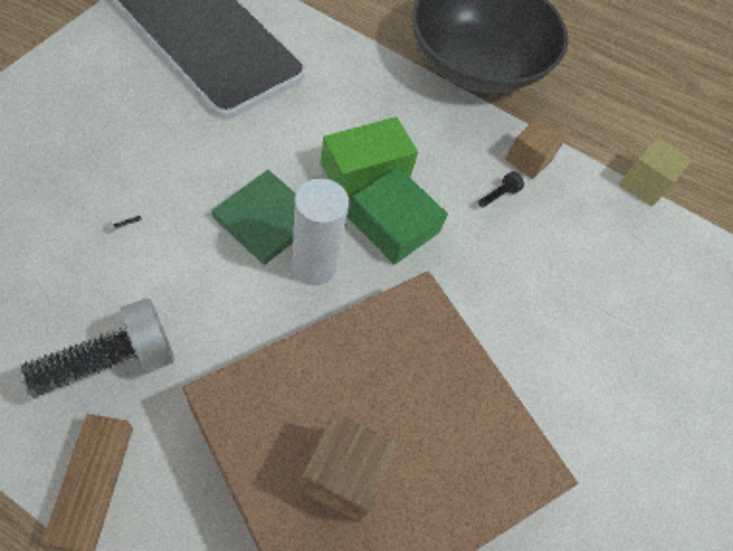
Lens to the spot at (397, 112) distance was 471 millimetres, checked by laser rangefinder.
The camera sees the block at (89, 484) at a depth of 300 millimetres.
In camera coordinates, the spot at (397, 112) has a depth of 471 millimetres.
